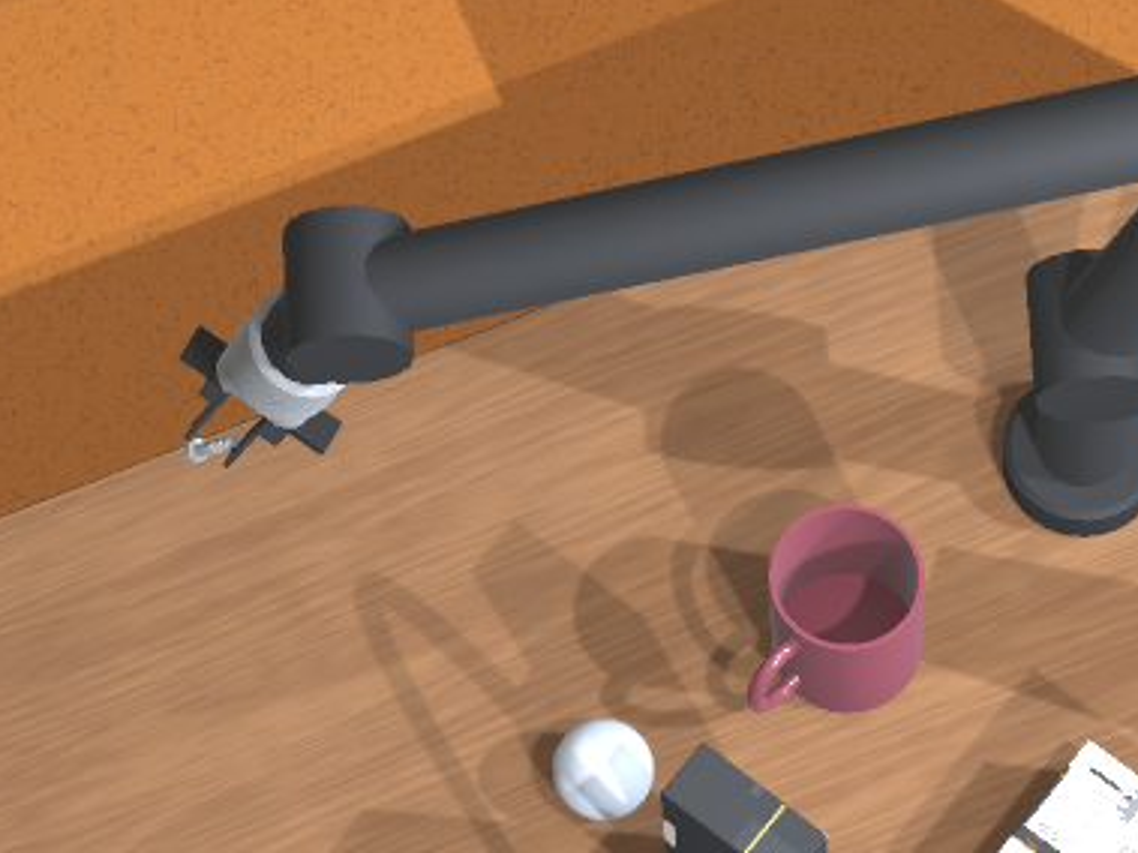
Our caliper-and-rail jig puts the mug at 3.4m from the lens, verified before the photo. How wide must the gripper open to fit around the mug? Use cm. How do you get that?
Distance from the camera ≈ 340.0 cm (given)
Endpoints: (773, 608), (923, 608)
Apparent size = 923 − 773 = 150 px
Focal length ≈ 5880 px
Real size = distance from the camera × apparent size / focal length = 340.0 × 150 / 5880 = 8.7 cm
